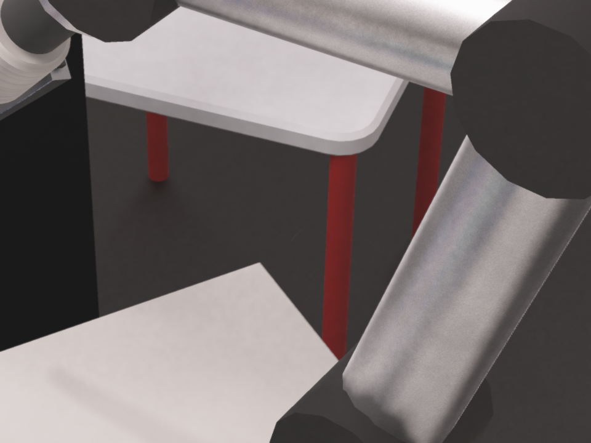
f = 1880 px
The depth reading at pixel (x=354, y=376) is 105.7 centimeters.
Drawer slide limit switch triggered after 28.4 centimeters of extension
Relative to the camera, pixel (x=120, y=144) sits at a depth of 265 centimeters.
